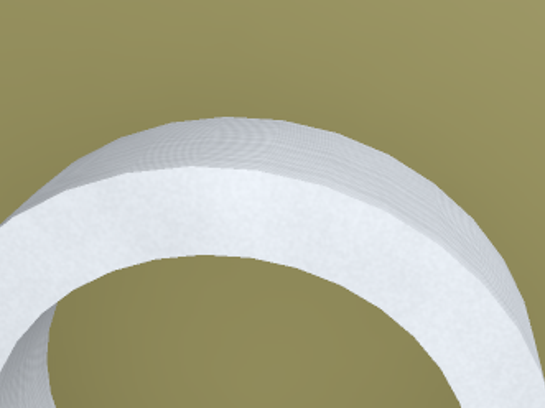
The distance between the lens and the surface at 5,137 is 5.8 inches.
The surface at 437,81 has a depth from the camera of 5.3 inches.
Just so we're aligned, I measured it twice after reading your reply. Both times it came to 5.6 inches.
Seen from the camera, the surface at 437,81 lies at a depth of 5.6 inches.
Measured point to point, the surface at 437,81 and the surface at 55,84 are 2.5 inches apart.
